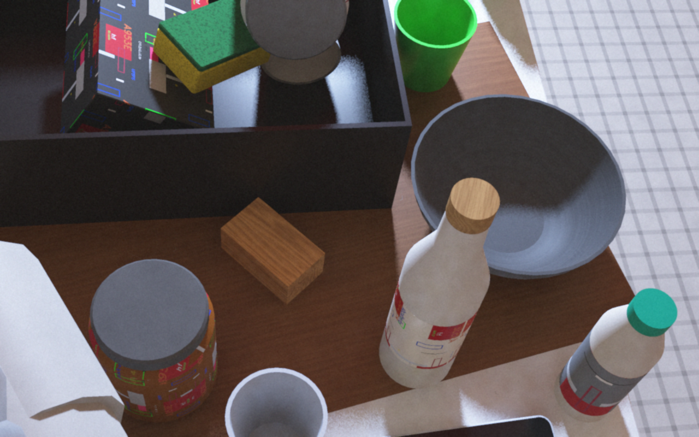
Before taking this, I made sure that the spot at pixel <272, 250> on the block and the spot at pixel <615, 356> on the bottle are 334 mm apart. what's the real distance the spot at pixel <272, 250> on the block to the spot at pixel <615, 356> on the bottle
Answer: 334 mm.
